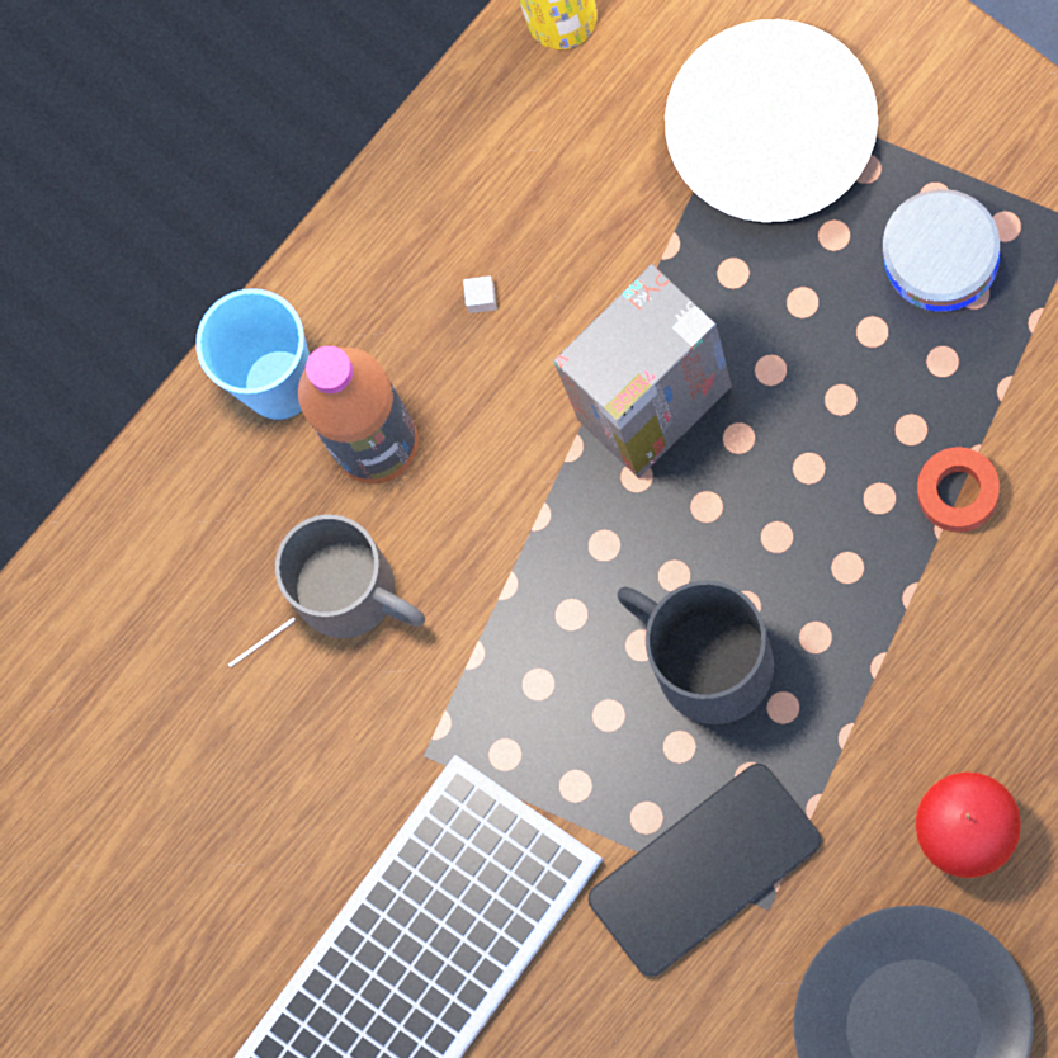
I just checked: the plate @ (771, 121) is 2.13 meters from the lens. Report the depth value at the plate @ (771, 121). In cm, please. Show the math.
Depth: about 213.0 cm (your figure)
There's nothing to calculate: the depth is 213.0 cm.
